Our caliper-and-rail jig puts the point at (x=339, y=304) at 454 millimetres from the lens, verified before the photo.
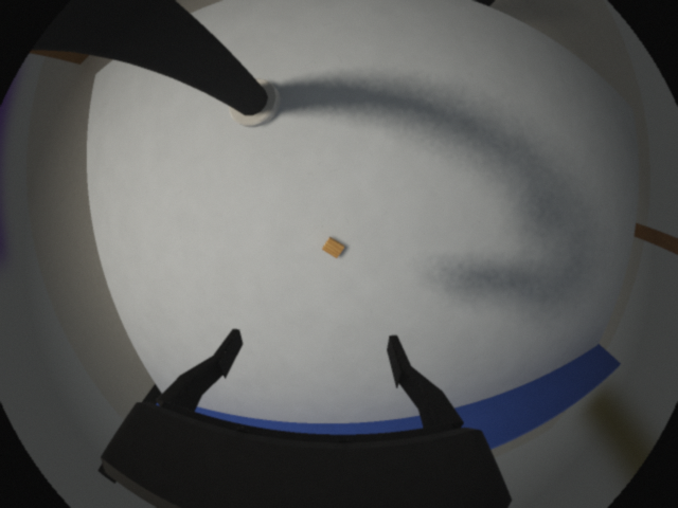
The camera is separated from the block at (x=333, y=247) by 402 millimetres.
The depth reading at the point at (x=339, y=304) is 454 millimetres.
